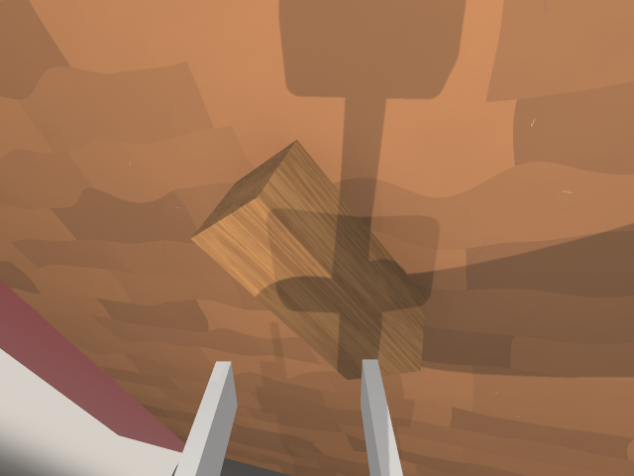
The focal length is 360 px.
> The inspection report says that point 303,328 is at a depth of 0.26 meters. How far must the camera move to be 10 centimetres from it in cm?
That would be 16 centimetres.
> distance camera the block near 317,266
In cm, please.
21.1 centimetres.
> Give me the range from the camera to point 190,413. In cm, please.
70.3 centimetres.
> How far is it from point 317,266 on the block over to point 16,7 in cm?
Straight line: 25.3 centimetres.
